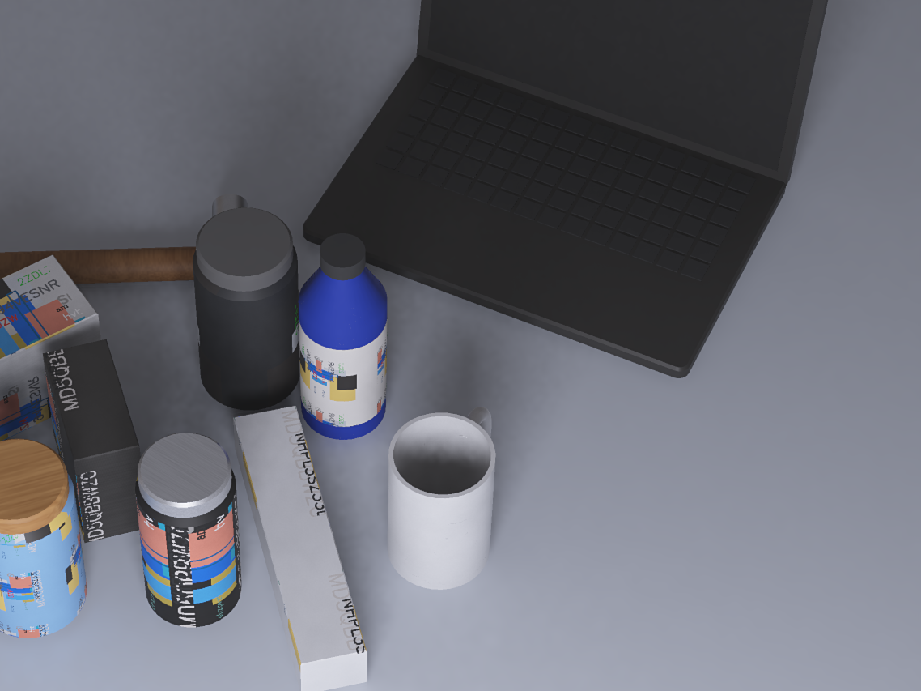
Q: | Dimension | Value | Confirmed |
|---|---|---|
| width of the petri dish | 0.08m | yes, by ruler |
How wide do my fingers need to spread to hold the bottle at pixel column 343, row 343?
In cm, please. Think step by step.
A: Distance ≈ 189.1 cm
Edge pixels: (299, 336), (386, 336)
Size in pixels = 386 − 299 = 87 px
Focal length ≈ 2810 px
Physical size = distance × size in pixels / focal length = 189.1 × 87 / 2810 = 5.9 cm
